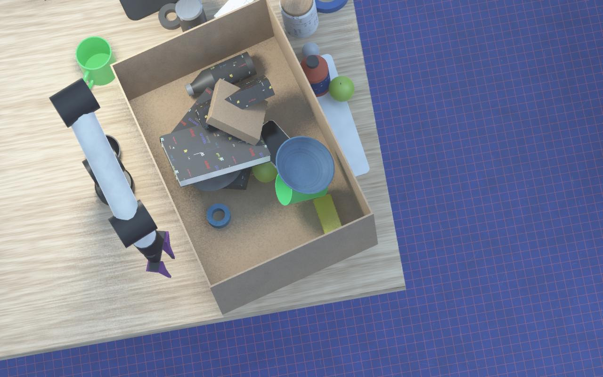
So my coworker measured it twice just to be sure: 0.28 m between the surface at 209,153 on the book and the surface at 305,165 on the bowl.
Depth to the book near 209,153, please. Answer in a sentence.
The camera is 5.34 m from the book near 209,153.
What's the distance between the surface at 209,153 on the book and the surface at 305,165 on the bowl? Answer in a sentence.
The answer is 0.28 m.
